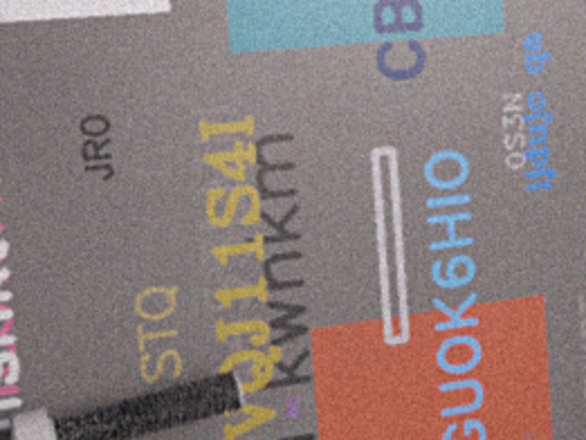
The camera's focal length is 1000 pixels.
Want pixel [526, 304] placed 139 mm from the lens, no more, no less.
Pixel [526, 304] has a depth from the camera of 135 mm.
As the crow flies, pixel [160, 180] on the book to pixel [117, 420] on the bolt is 28 mm.
